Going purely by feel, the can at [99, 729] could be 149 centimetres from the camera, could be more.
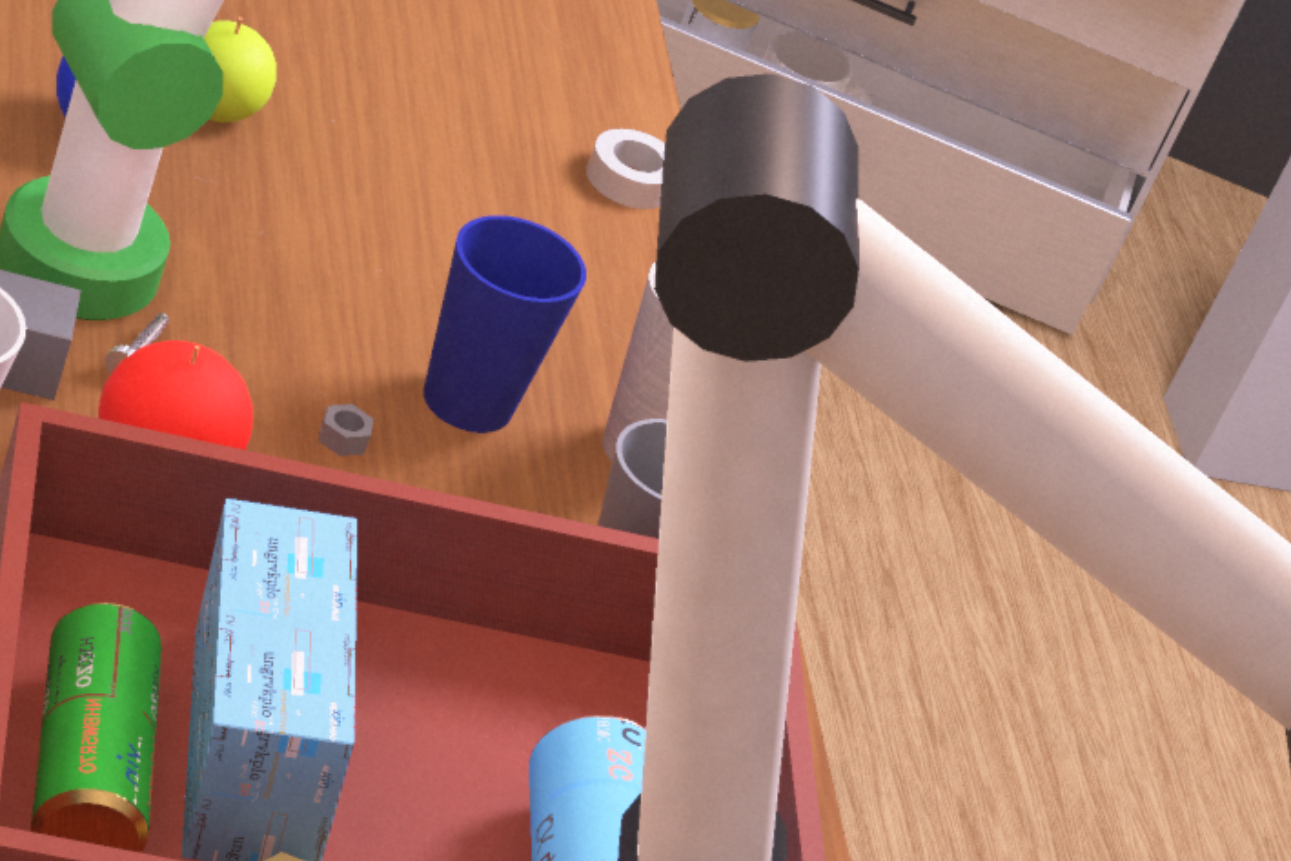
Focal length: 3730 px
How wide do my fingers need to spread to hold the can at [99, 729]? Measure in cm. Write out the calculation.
Depth: about 171.9 cm
Opposite edges: (42, 719), (156, 731)
Span in the image = sqrt((156 - 42)^2 + (731 - 719)^2) = 115 px
Real span = depth * span in the image / focal length = 171.9 * 115 / 3730 = 5.3 cm
